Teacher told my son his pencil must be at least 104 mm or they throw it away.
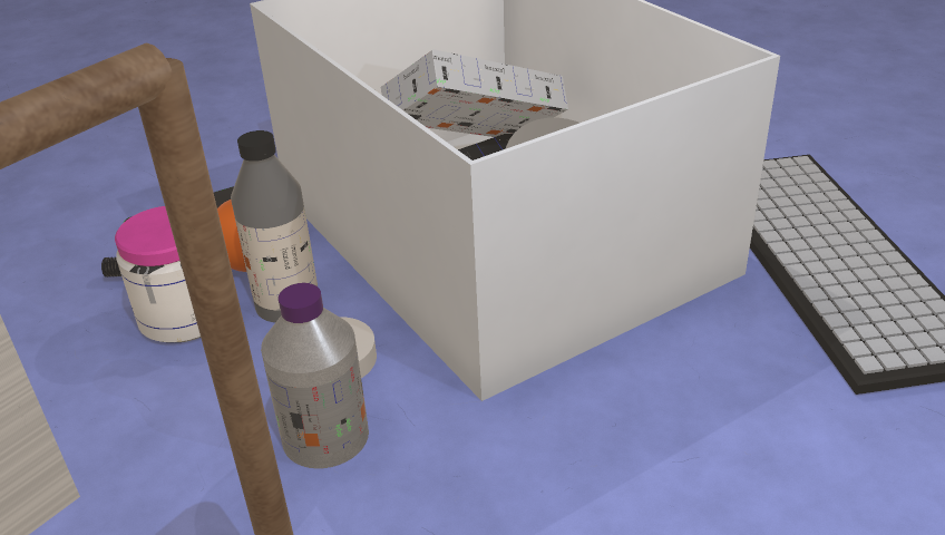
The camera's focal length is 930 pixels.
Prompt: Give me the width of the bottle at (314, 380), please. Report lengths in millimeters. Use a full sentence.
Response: The width across the bottle at (314, 380) works out to 66 mm.

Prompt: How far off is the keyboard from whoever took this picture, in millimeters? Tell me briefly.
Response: The keyboard is at a depth of 844 mm.

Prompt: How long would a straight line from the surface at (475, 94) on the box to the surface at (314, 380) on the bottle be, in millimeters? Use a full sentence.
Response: From the surface at (475, 94) on the box to the surface at (314, 380) on the bottle it is 360 mm.

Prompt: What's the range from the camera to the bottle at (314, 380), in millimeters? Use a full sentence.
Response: Relative to the camera, the bottle at (314, 380) sits at a depth of 657 mm.

